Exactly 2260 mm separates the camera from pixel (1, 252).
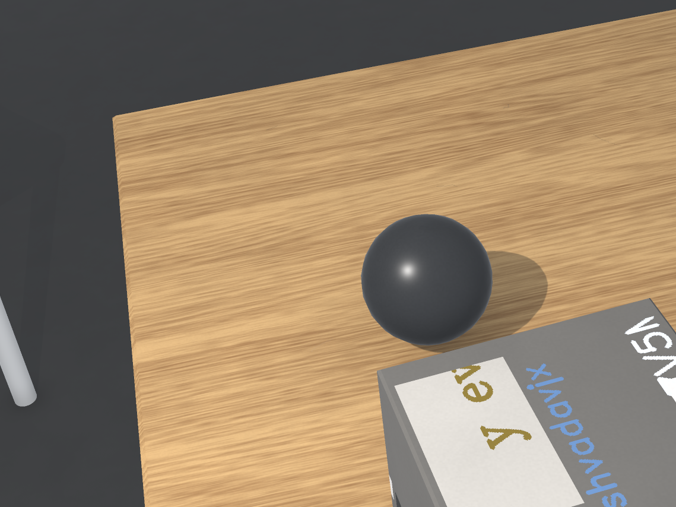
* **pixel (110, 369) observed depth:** 1975 mm
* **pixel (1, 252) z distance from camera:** 2260 mm
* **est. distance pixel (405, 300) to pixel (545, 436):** 149 mm
